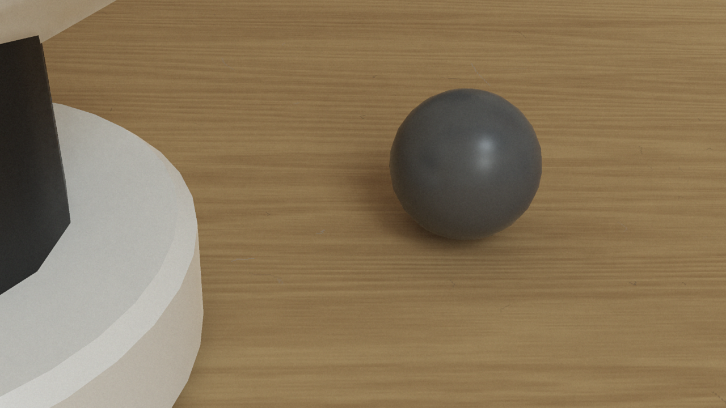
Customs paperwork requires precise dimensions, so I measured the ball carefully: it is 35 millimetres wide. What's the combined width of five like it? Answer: 175 millimetres.
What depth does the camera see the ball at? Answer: About 185 millimetres.
